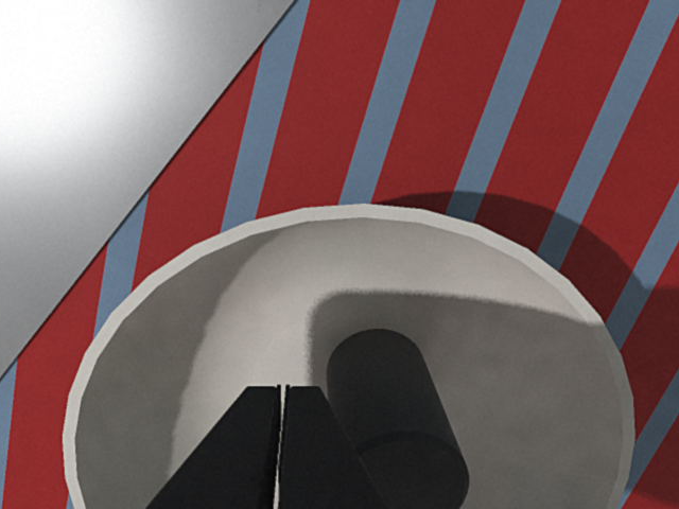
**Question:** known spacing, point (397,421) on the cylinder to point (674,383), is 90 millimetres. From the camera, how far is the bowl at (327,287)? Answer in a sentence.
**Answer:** The camera sees the bowl at (327,287) at a depth of 123 millimetres.

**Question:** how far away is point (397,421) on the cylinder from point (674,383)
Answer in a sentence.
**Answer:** The 3D distance between point (397,421) on the cylinder and point (674,383) comes to 90 millimetres.

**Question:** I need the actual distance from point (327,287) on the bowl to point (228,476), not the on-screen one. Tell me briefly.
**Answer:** Straight-line distance, point (327,287) on the bowl to point (228,476): 64 millimetres.

